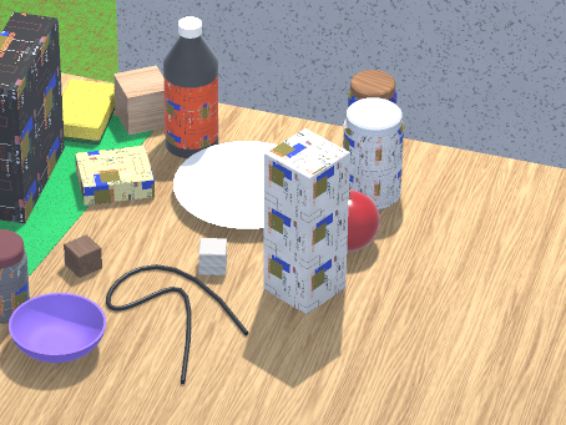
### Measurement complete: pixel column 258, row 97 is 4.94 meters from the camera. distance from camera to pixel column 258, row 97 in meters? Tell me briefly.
4.94 meters.

